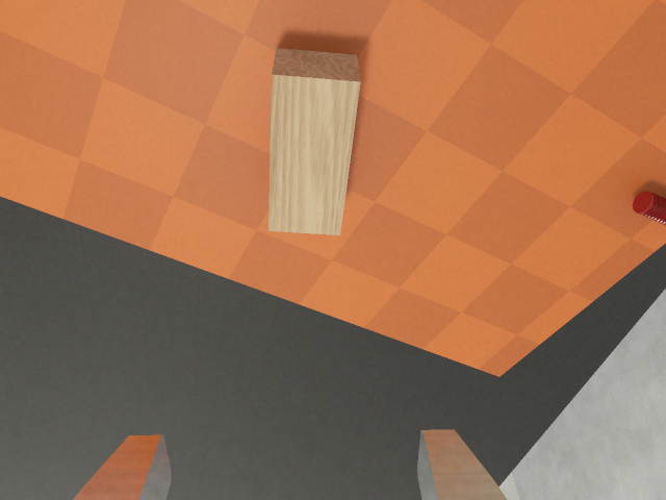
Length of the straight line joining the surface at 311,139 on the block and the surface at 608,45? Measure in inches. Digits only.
6.7
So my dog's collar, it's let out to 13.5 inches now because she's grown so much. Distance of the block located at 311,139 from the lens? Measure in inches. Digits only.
11.3
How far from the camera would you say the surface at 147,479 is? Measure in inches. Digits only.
4.1
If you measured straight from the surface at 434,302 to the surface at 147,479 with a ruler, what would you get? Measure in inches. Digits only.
13.4
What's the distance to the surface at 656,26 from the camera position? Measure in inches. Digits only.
11.3
